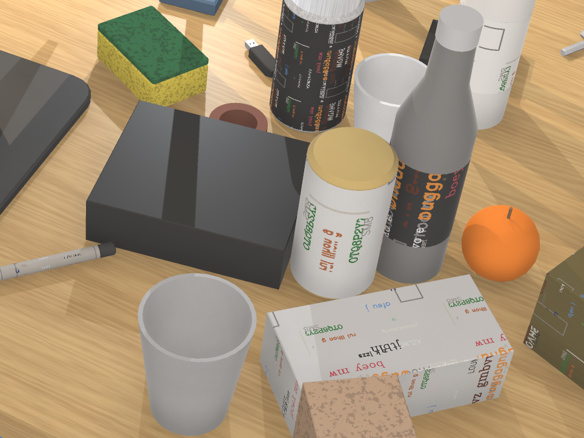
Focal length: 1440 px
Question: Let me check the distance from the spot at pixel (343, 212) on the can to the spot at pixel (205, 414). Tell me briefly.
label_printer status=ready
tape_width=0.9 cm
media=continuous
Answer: Around 17.5 cm, point to point.

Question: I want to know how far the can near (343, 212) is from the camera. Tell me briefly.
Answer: Roughly 102.1 cm from the viewpoint.

